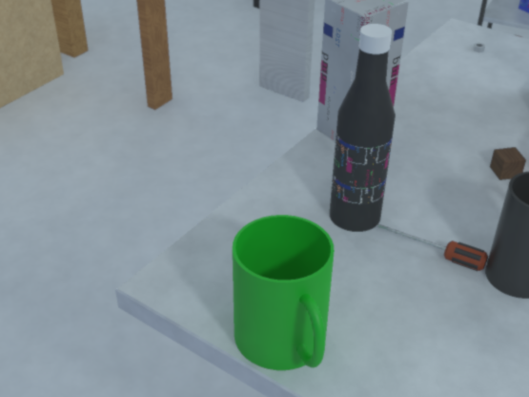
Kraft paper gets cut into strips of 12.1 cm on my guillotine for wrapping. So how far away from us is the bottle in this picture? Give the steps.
Real size: about 5.8 cm
Endpoints: (336, 125), (392, 130)
Size in the image = sqrt((392 - 336)^2 + (130 - 125)^2) = 56 px
Focal length: about 750 px
Distance = focal length * real size / size in the image = 750 * 5.8 / 56 = 77.7 cm
